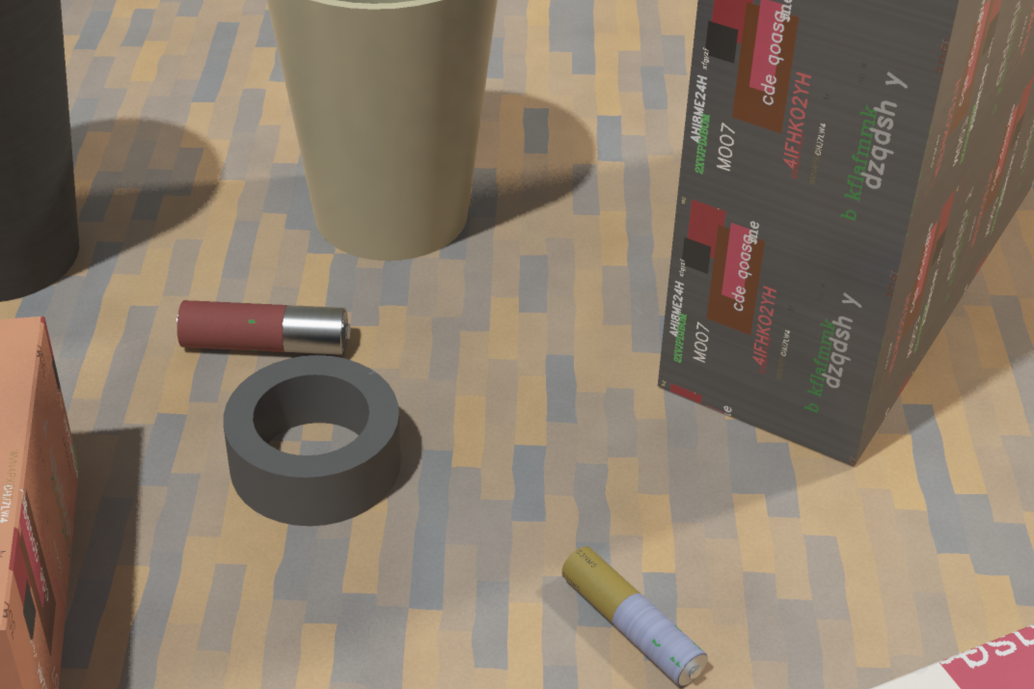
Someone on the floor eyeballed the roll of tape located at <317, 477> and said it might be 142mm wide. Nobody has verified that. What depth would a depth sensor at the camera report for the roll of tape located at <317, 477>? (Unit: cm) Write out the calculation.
Real size ≈ 4.7 cm
Opposite edges: (226, 444), (399, 436)
Size in the image = √((399 − 226)² + (444 − 436)²) = 173 px
Focal length ≈ 1630 px
Distance = focal length × real size / size in the image = 1630 × 4.7 / 173 = 44.3 cm
